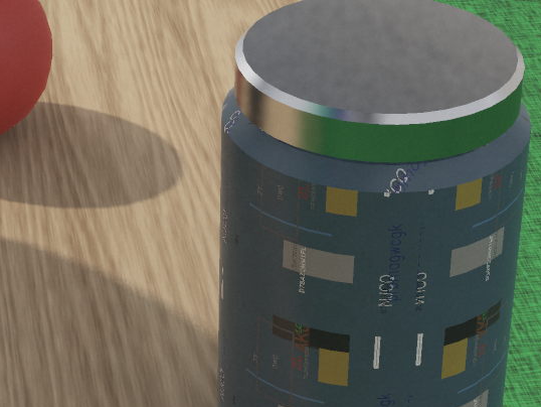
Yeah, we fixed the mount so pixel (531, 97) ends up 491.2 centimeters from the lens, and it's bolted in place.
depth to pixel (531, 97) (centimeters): 491.2
